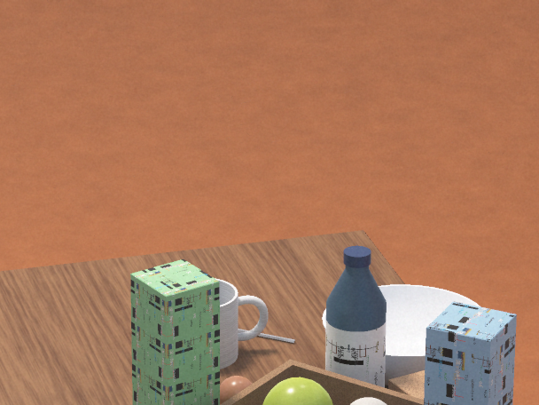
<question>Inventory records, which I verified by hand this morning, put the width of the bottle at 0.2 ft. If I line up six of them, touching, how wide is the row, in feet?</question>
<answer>1.2</answer>
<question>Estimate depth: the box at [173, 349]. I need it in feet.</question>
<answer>10.5</answer>
